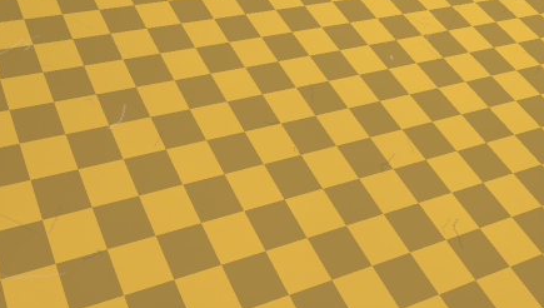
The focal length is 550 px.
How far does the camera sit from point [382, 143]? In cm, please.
24.4 cm
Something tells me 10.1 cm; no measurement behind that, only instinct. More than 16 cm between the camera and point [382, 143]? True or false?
True
